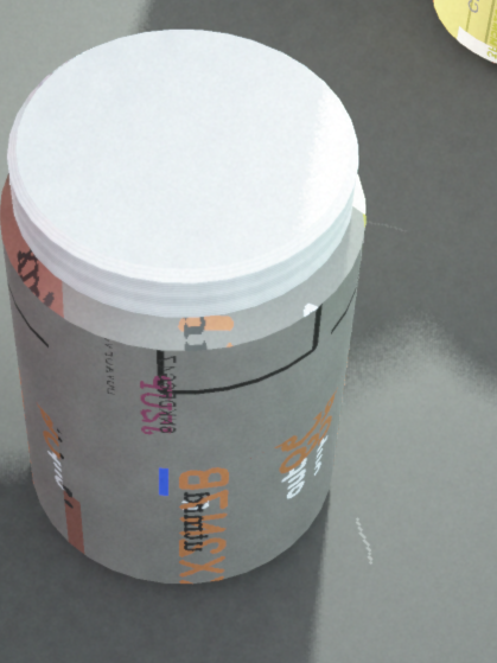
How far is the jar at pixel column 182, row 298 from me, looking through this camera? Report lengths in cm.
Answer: approximately 34.3 centimeters
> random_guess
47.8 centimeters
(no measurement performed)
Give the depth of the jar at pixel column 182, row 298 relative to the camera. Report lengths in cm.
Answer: approximately 34.3 centimeters
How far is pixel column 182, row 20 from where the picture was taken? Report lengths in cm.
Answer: approximately 56.8 centimeters
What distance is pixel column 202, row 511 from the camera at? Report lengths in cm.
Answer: approximately 40 centimeters
